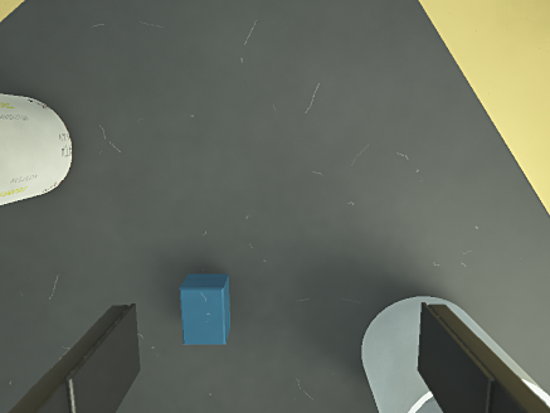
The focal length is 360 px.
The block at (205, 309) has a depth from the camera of 23.6 cm.
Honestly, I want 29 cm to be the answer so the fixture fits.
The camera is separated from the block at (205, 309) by 23.6 cm.
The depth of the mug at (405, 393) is 19.2 cm.
